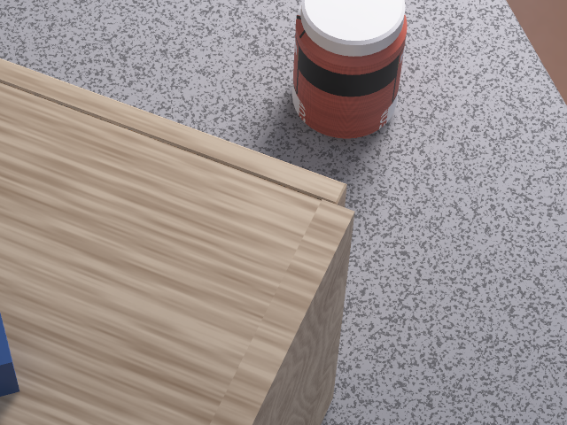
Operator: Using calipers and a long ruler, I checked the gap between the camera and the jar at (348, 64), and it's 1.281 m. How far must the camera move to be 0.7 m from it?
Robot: 0.581 m
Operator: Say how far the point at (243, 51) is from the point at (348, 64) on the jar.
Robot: 0.174 m
